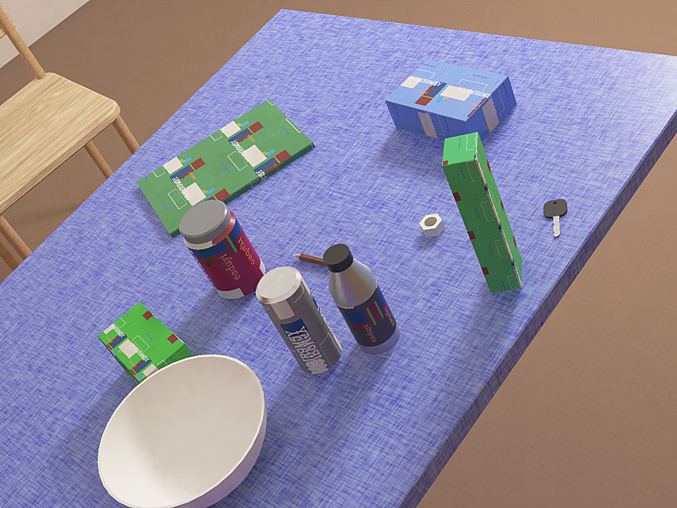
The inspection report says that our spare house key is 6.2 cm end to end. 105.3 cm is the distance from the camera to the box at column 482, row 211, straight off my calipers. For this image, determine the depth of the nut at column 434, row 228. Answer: 123.2 cm
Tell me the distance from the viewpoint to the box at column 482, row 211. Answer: 105.3 cm
